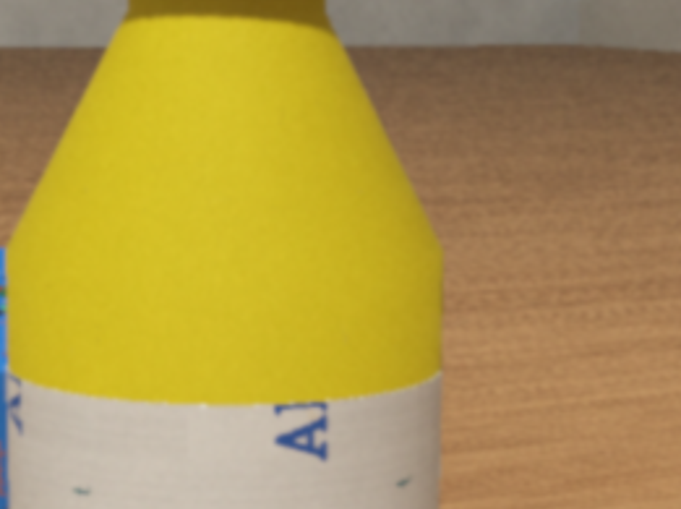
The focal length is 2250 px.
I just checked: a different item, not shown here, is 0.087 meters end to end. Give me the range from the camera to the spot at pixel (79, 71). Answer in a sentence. Seen from the camera, the spot at pixel (79, 71) lies at a depth of 2.927 meters.
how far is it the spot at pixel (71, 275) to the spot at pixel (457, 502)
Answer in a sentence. The 3D distance between the spot at pixel (71, 275) and the spot at pixel (457, 502) comes to 0.356 meters.
